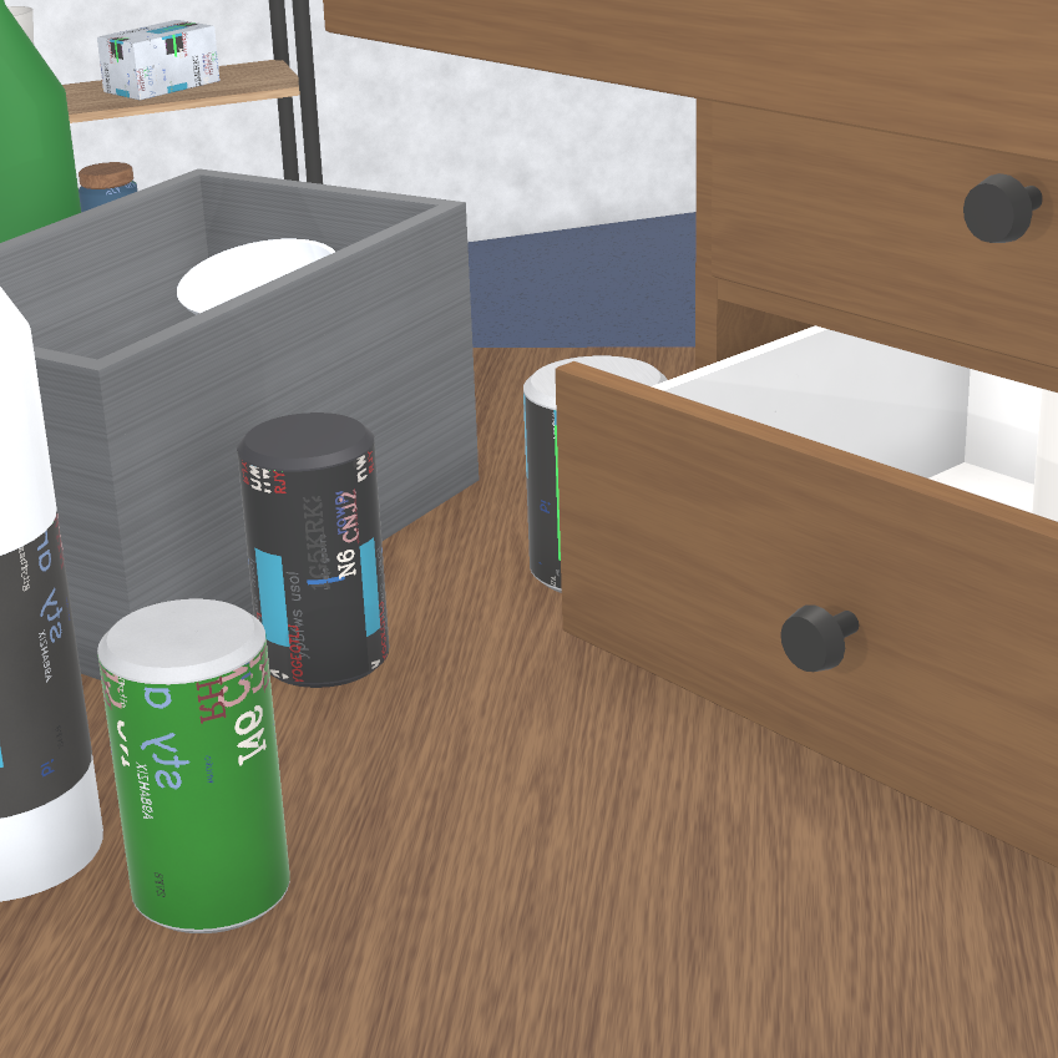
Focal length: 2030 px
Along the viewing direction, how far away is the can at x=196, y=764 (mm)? 781 mm
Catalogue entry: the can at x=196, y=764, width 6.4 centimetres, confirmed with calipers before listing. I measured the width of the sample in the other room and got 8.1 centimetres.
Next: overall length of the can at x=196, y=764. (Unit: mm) 133 mm
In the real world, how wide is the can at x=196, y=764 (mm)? 64 mm
